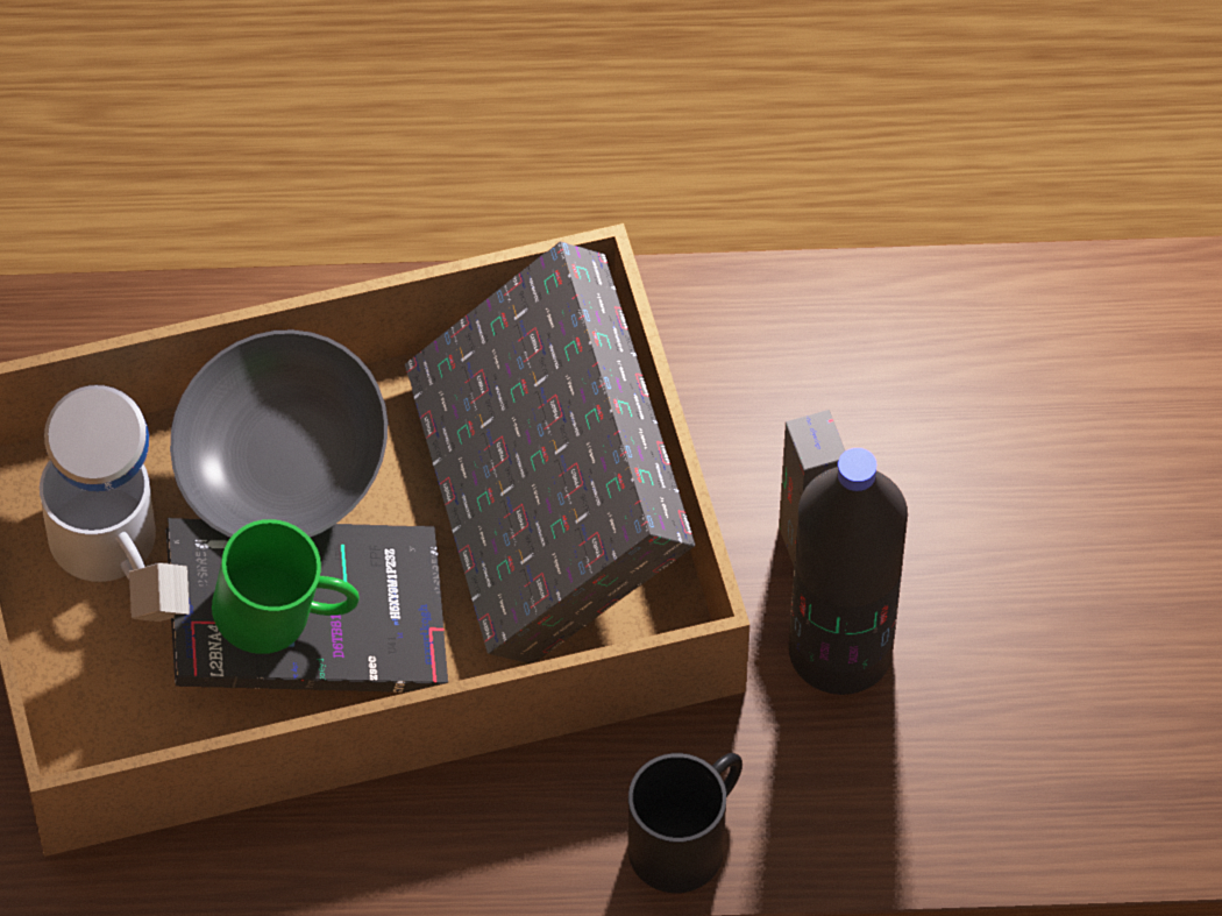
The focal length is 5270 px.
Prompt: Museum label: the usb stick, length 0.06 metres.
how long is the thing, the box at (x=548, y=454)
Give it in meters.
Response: The true length of the box at (x=548, y=454), not its pixel size, is 0.3 metres.

